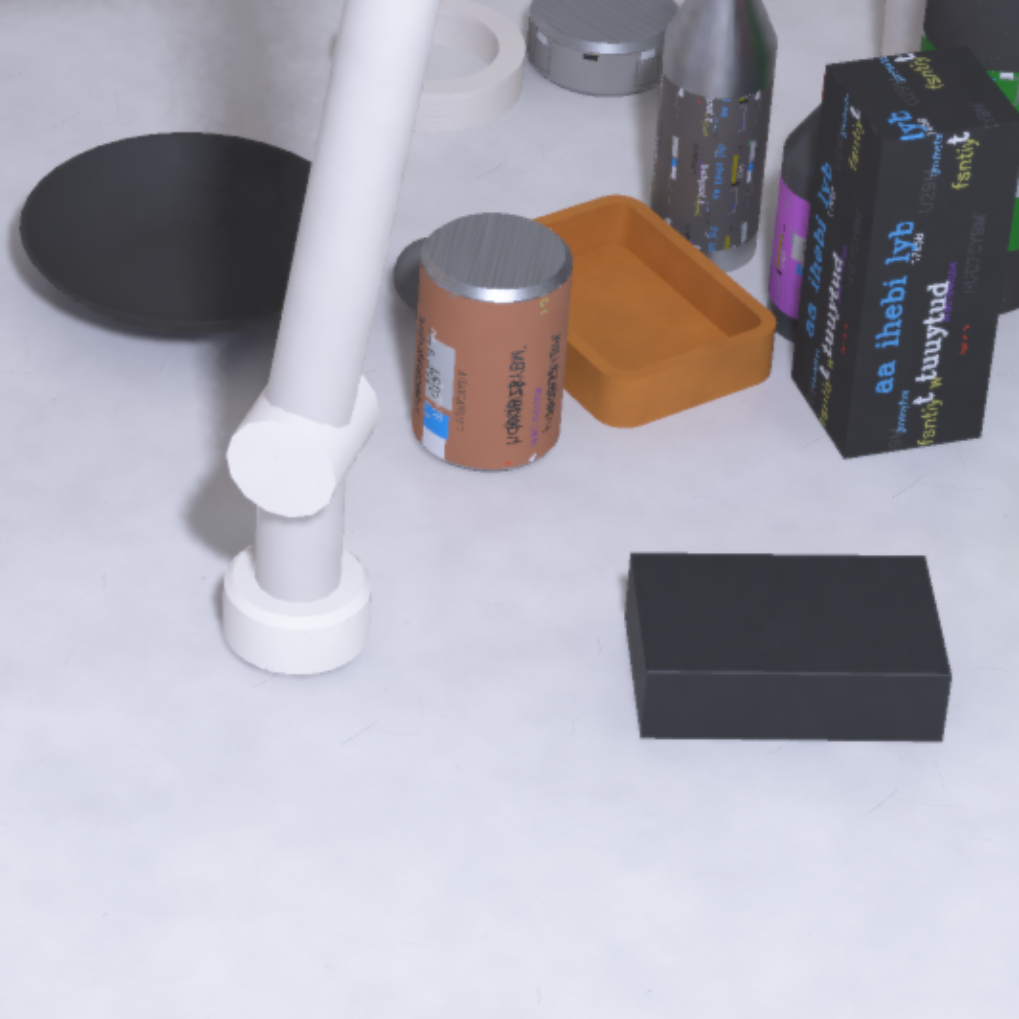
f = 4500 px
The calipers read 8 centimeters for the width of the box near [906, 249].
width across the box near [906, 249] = 8 centimeters
